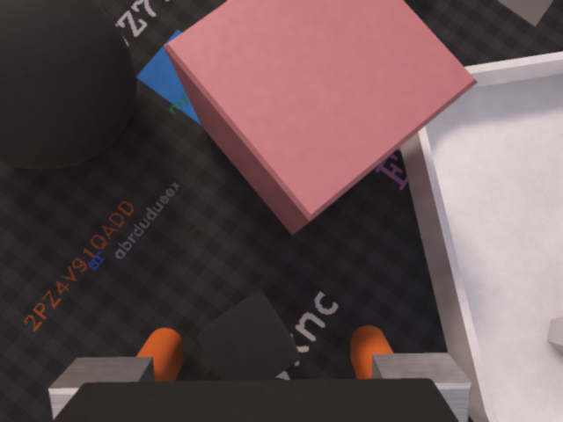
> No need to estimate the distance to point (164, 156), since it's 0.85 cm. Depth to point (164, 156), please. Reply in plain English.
I think there's been a mix-up: it looks like 15.6 cm, not 0.85 cm.
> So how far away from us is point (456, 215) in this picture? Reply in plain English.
It's 15.6 cm away.
